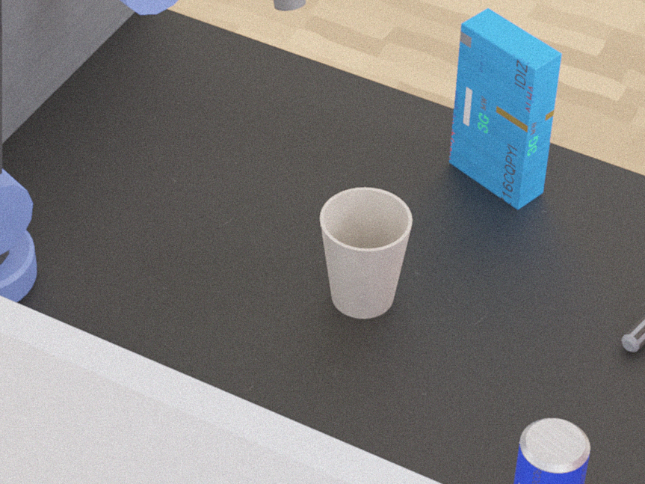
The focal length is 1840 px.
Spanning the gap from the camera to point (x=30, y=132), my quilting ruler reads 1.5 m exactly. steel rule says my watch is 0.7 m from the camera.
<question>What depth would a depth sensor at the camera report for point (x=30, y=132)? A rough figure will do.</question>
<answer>1.5 m</answer>
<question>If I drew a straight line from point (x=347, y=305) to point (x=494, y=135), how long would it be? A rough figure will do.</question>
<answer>0.2 m</answer>
